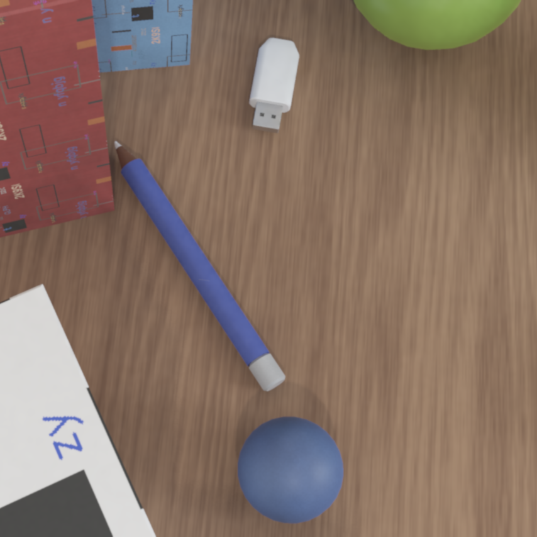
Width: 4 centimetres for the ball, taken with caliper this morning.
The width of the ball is 4 centimetres.
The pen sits 45.1 centimetres from the camera.
